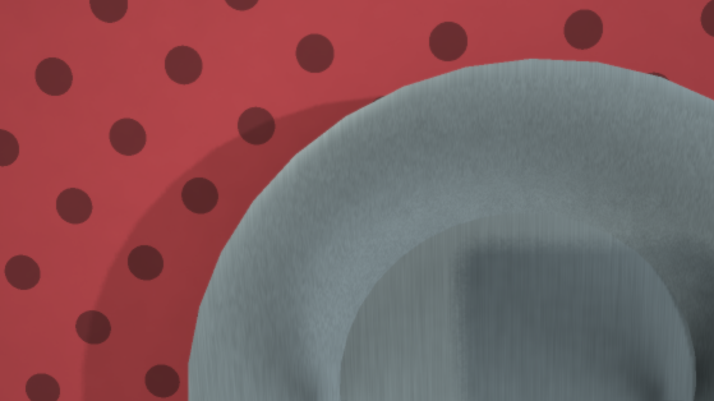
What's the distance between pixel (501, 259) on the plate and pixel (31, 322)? About 11.4 centimetres
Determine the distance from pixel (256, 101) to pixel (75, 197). About 4.9 centimetres
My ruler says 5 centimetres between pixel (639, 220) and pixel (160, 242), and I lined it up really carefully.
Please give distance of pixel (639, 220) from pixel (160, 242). 5 centimetres
